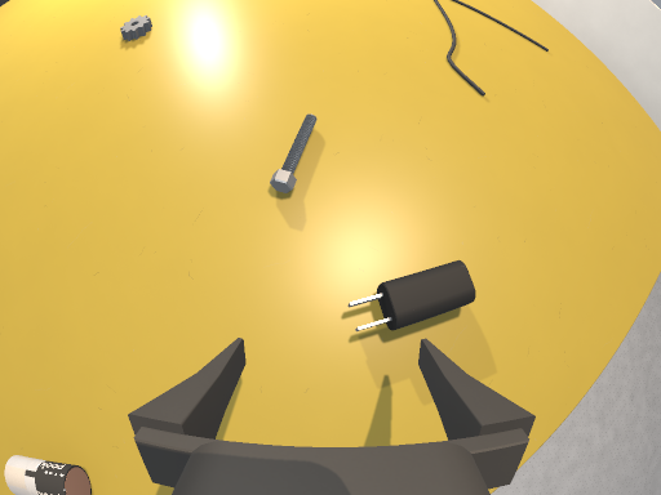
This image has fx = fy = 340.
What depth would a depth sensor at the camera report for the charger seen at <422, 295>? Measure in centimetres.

15.7

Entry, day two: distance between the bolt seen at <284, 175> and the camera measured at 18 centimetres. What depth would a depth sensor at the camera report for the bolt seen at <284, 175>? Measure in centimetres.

18

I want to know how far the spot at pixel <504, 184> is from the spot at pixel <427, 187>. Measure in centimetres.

6.1

